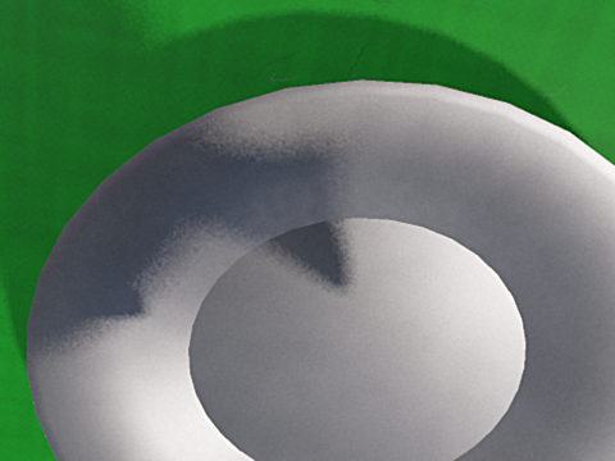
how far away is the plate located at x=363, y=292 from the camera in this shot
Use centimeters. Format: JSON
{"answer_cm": 15.3}
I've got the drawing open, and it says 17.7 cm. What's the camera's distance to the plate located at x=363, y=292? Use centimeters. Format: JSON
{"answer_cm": 17.7}
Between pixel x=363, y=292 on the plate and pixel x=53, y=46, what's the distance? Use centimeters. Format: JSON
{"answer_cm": 11.3}
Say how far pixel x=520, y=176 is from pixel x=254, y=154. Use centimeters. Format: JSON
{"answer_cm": 7}
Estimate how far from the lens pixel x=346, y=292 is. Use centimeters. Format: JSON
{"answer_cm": 17.7}
